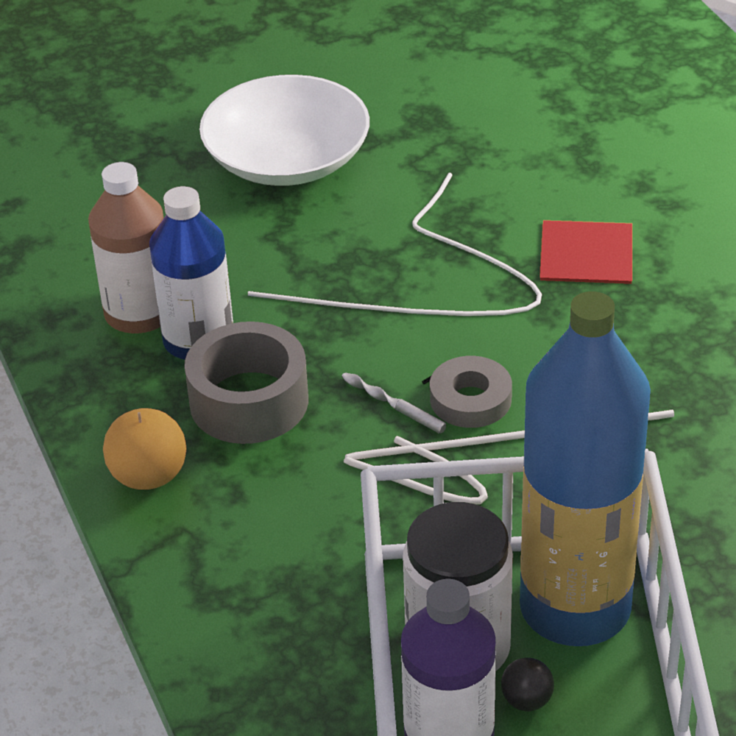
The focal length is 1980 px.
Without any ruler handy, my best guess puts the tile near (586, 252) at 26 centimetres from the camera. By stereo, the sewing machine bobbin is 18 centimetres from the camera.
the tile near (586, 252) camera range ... 187 centimetres.
